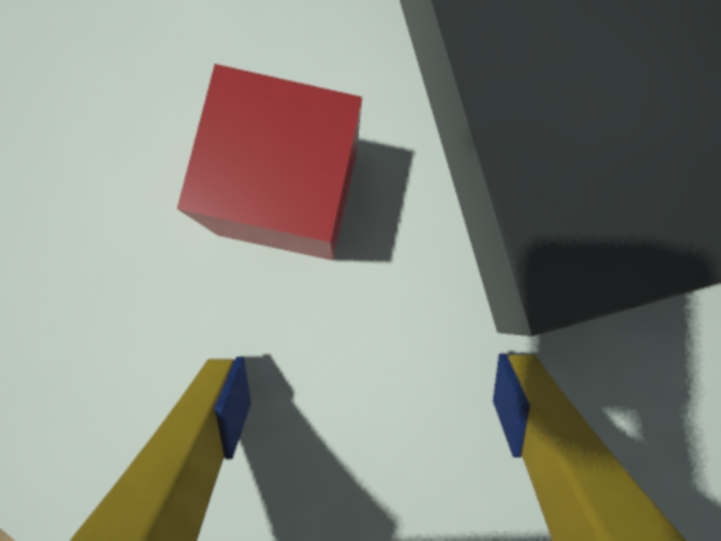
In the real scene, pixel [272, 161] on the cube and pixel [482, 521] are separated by 10.4 centimeters, point to point.
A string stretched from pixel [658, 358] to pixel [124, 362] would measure 14.3 centimeters.
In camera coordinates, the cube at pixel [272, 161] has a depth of 9.6 centimeters.
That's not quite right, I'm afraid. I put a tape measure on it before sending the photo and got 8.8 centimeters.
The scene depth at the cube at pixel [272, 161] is 8.8 centimeters.
